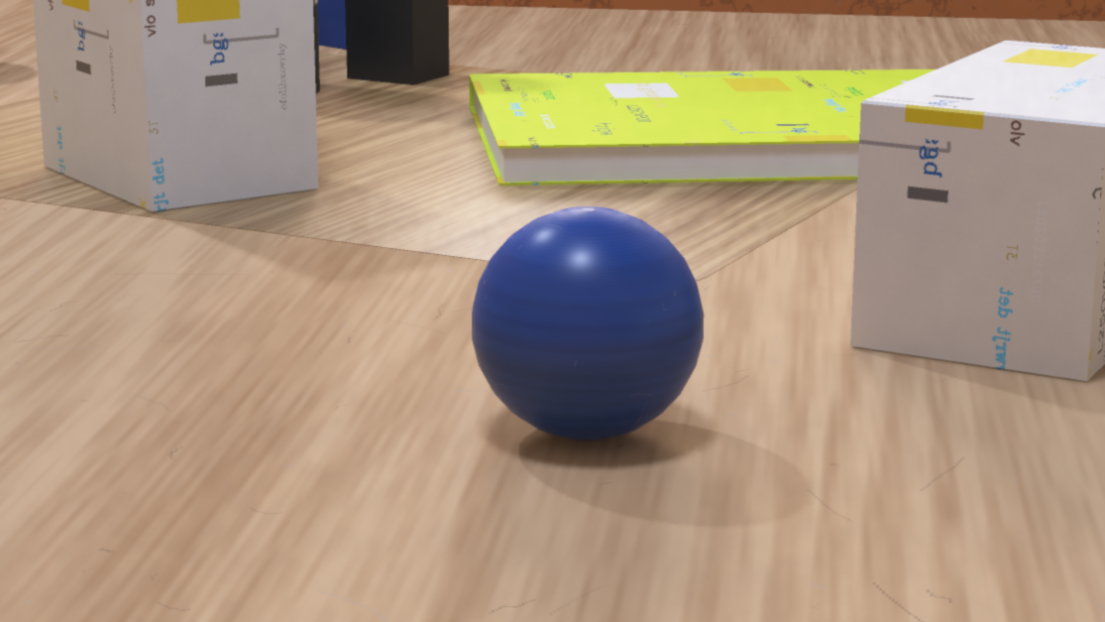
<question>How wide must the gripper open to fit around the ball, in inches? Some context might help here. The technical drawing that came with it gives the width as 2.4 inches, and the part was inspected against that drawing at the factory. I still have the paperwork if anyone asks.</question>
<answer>2.4 inches</answer>
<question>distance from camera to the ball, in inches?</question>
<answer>about 21.9 inches</answer>
